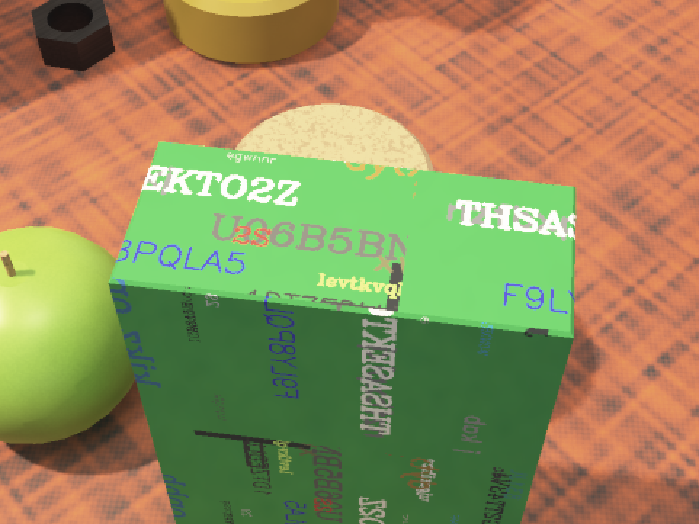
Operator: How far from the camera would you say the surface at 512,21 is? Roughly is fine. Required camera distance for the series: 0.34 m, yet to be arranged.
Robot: about 0.52 m
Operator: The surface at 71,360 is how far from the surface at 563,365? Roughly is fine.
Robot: about 0.18 m
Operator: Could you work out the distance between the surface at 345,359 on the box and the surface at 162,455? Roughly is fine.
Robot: about 0.07 m
